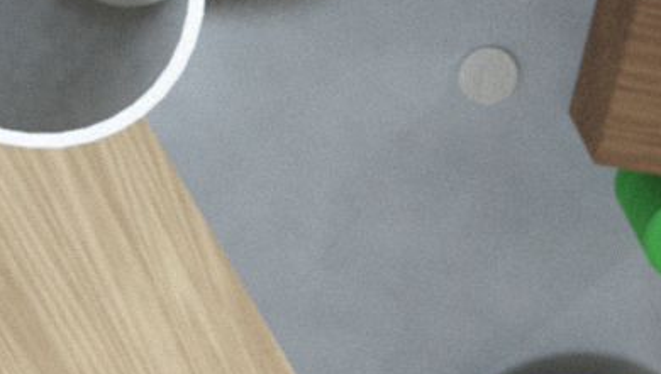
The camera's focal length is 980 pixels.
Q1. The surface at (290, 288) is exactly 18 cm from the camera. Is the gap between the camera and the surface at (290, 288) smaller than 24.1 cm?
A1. Yes

